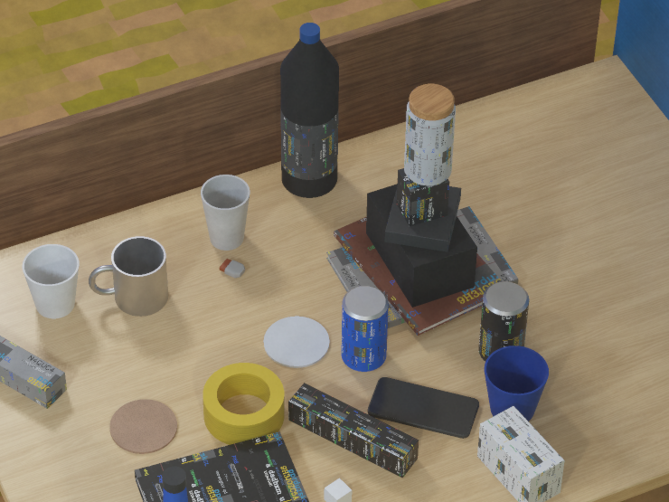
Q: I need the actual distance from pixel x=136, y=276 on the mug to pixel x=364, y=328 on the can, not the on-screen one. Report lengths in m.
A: 0.3
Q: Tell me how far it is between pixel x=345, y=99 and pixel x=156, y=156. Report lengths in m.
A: 0.3
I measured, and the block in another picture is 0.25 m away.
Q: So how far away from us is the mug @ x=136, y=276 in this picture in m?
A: 3.5
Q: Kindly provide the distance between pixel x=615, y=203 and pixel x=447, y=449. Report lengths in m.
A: 0.6
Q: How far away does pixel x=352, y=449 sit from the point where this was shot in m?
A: 3.3
